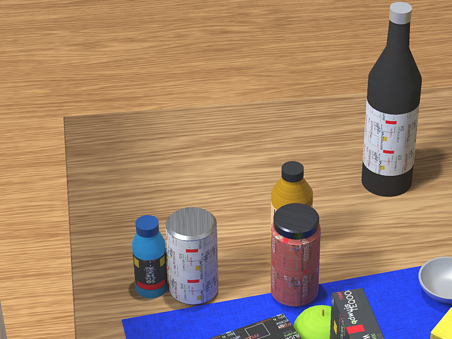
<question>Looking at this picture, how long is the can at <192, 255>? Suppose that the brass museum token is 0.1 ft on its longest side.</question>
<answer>About 0.4 ft</answer>
